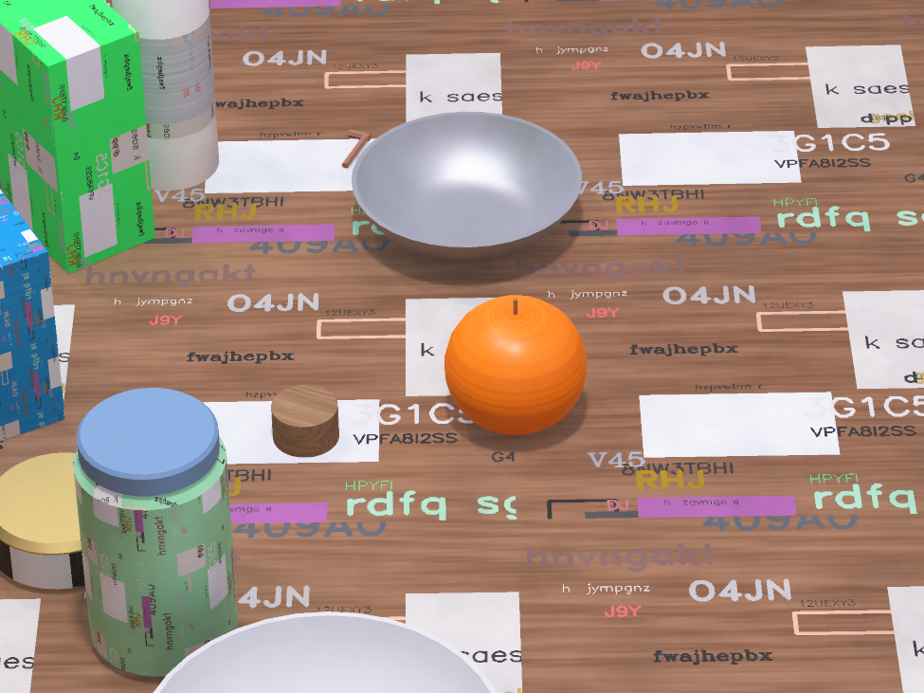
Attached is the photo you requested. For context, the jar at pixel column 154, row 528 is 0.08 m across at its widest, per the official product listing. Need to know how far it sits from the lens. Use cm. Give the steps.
Real span ≈ 8.0 cm (given)
Endpoints: (81, 539), (230, 524)
Span in the image = √((230 − 81)² + (539 − 524)²) = 150 px
Focal length ≈ 3700 px
Depth = focal length × real span ÷ span in the image = 3700 × 8.0 ÷ 150 = 197.3 cm
